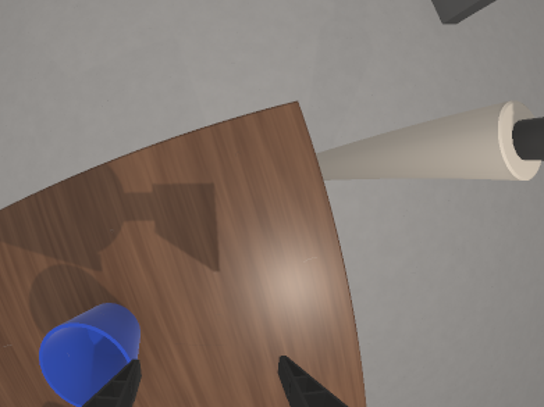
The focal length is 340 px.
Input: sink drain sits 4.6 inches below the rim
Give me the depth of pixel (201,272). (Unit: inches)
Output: Around 11 inches
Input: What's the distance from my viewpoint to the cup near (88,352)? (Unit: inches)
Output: Around 9.7 inches
